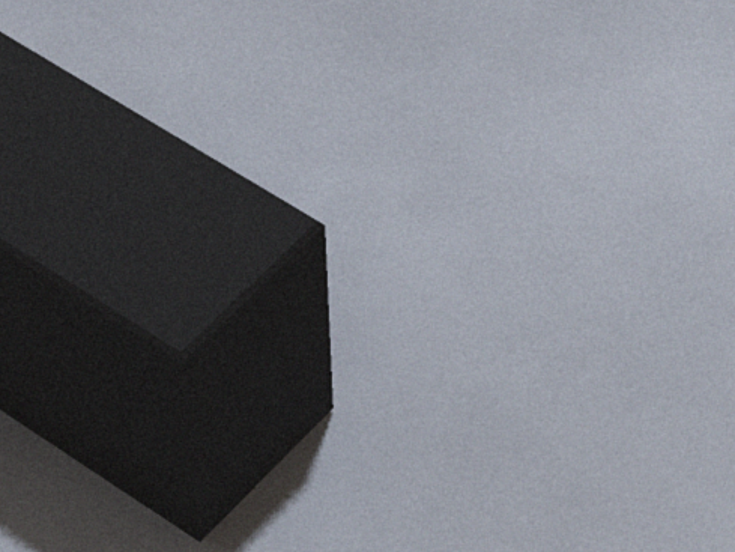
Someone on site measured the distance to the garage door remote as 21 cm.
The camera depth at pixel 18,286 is 41.3 cm.
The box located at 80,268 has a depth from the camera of 40.6 cm.
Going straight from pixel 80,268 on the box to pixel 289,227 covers 2.7 cm.
